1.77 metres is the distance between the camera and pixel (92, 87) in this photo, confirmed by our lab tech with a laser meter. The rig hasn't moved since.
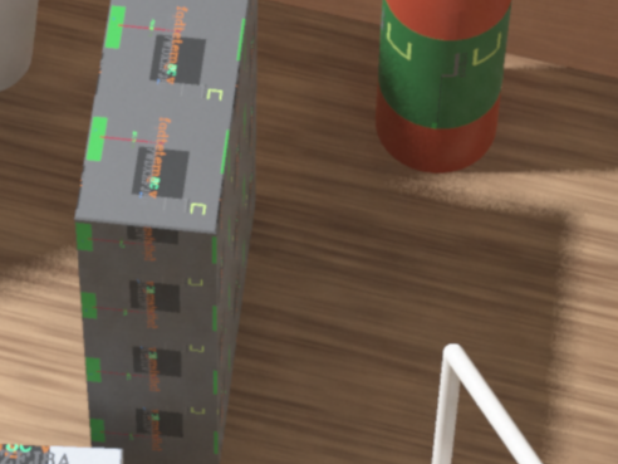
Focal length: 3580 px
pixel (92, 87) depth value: 1.77 metres.
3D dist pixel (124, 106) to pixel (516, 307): 0.29 metres.
